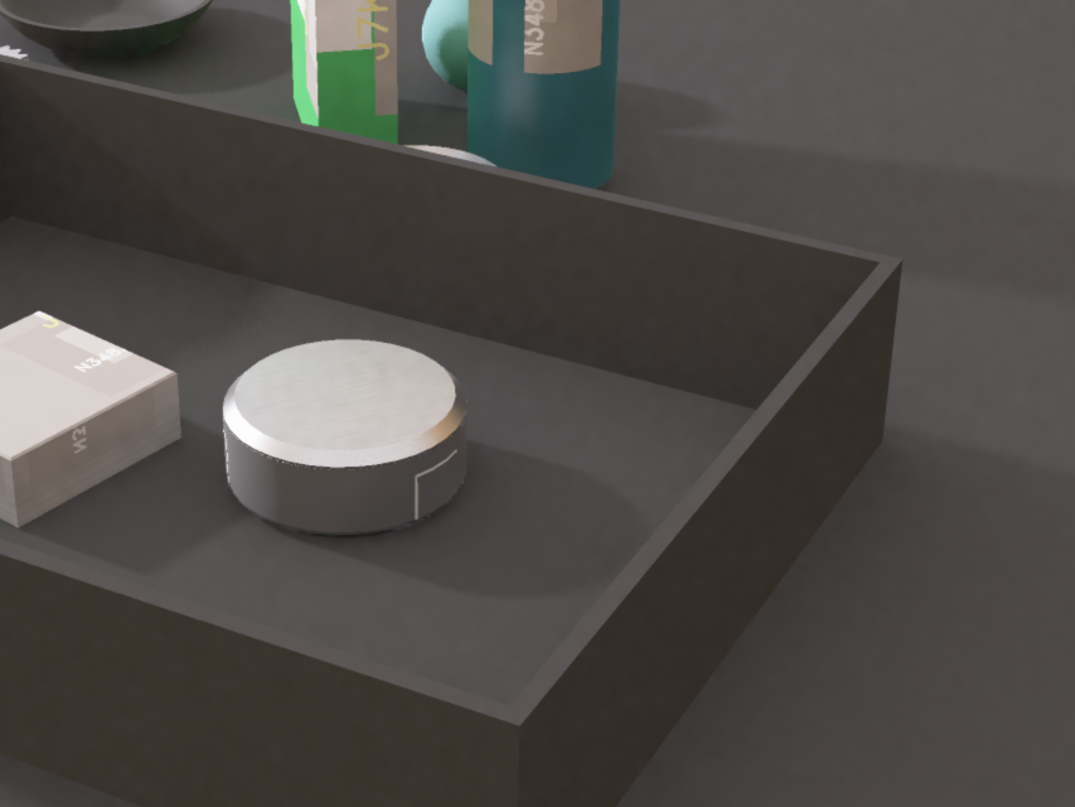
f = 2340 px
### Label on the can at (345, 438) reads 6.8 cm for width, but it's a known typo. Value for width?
approximately 8.3 cm

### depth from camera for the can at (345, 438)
approximately 79 cm

